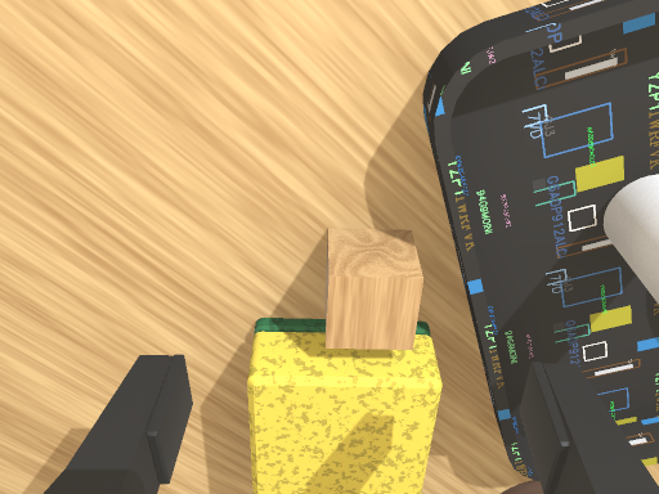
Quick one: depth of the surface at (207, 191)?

Estimated at 17.5 cm.

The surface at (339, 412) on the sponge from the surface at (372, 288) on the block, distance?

I'd say 4.5 cm.

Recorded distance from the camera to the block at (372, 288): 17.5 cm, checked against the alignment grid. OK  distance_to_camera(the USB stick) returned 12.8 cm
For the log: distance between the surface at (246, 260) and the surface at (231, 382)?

I get 5.8 cm.

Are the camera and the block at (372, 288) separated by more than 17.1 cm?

yes

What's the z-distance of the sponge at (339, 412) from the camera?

19.7 cm.

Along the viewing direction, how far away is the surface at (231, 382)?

23.3 cm from the camera.

